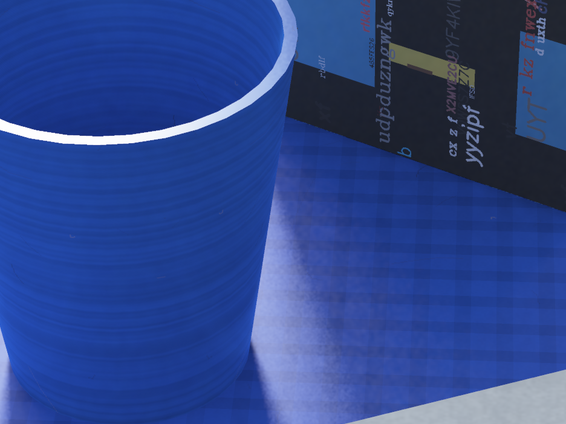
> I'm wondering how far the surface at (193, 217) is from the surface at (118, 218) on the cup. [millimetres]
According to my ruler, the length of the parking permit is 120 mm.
~17 mm
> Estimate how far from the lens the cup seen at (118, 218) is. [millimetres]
~559 mm
